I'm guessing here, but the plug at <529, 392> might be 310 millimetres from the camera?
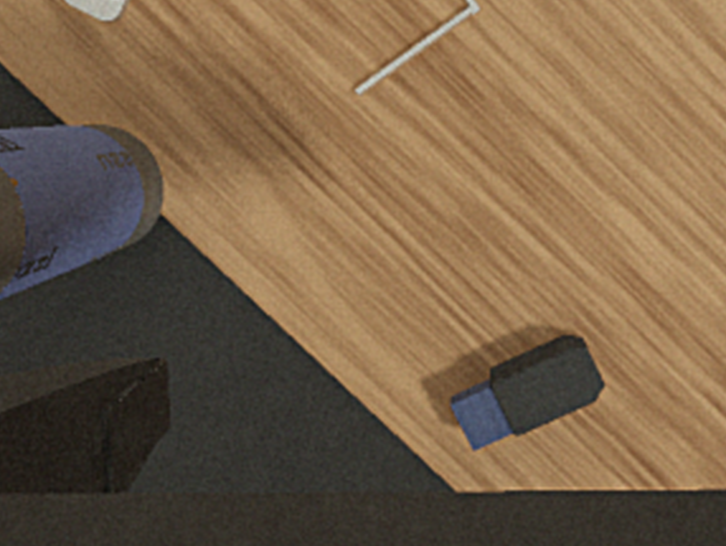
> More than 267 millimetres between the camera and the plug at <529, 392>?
no
